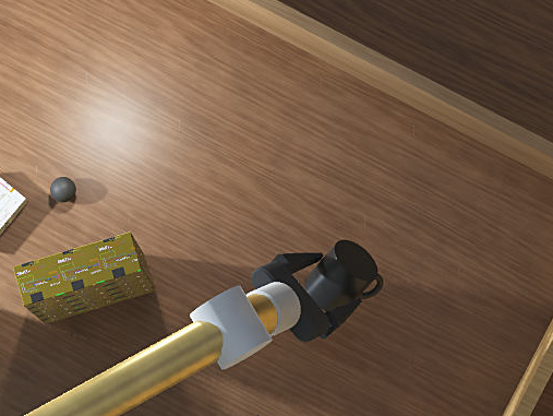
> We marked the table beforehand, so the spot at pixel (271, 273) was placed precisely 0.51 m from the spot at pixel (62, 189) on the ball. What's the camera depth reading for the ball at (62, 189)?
About 4.32 m.
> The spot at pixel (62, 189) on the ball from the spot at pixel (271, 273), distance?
0.51 m.
